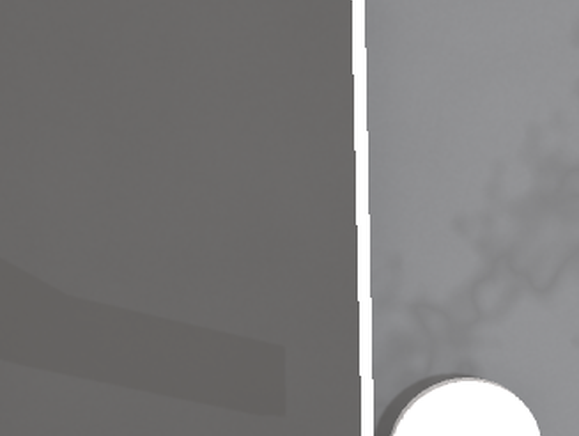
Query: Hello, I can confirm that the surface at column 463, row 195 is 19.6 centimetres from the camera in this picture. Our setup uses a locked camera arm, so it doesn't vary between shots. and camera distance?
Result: 19.6 centimetres
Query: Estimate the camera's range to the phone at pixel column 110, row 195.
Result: 18 centimetres
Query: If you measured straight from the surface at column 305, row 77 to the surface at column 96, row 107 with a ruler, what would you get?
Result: 4.3 centimetres
